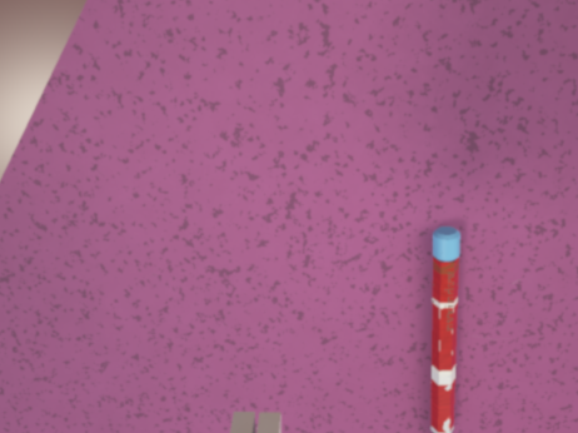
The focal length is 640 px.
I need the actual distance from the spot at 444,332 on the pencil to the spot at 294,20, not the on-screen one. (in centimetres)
10.2
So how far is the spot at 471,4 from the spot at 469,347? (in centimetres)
10.6
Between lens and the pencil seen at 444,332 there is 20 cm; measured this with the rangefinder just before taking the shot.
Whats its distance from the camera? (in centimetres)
20
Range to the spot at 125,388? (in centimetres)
22.8
